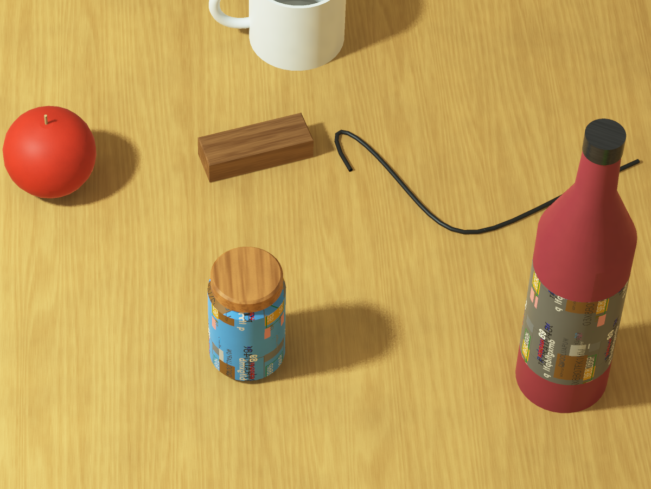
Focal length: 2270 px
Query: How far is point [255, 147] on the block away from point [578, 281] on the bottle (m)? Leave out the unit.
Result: 0.4
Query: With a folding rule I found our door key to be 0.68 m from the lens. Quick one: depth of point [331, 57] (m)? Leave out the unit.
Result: 2.1
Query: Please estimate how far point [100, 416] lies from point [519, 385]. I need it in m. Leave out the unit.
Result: 0.3
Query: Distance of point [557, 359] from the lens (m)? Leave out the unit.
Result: 1.8
